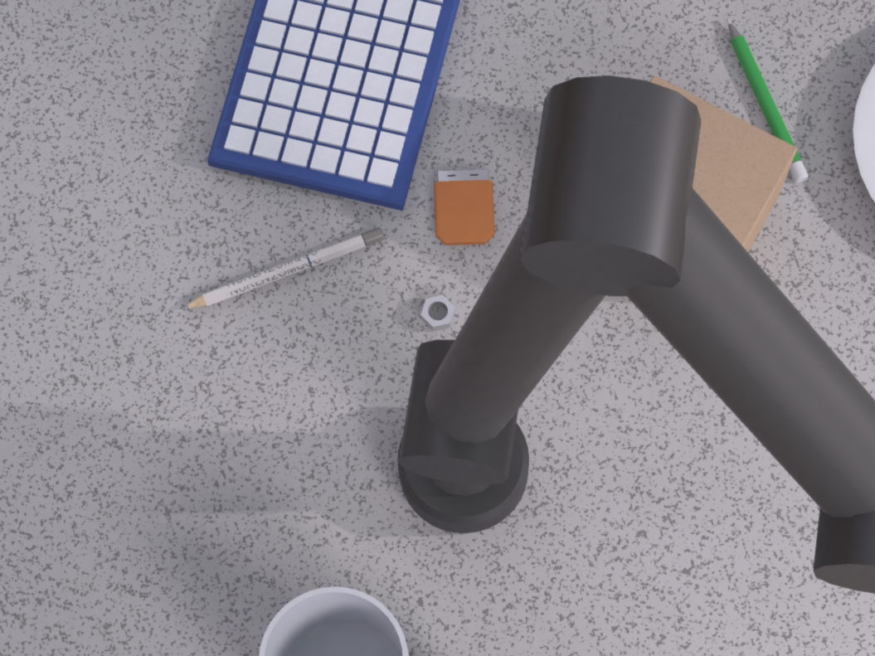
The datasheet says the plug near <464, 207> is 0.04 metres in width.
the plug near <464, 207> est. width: 0.04 metres
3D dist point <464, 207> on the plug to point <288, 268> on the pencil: 0.13 metres
